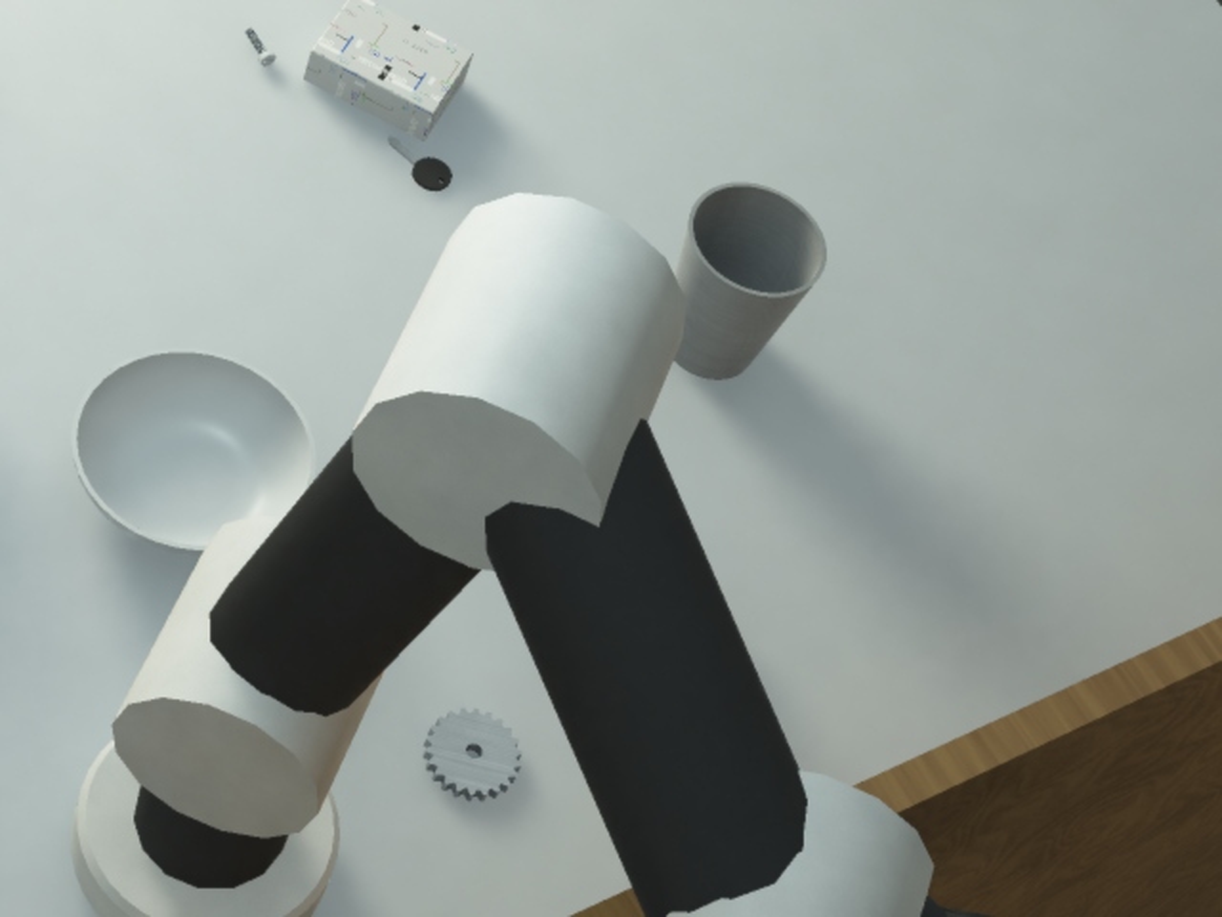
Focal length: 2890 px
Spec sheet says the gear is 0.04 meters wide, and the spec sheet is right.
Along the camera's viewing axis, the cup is 1.37 meters out.
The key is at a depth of 1.39 meters.
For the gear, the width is 0.04 meters.
